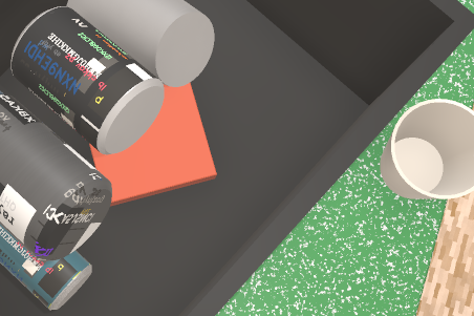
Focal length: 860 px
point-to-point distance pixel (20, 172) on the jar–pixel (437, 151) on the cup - 40 cm
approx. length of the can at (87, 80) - 12 cm
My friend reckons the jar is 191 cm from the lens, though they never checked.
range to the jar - 66 cm
